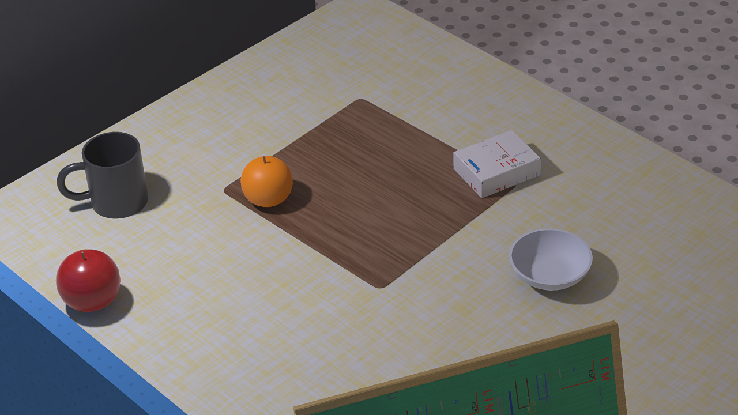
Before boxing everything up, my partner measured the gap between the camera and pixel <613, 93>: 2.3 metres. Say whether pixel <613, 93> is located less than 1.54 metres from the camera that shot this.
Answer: No
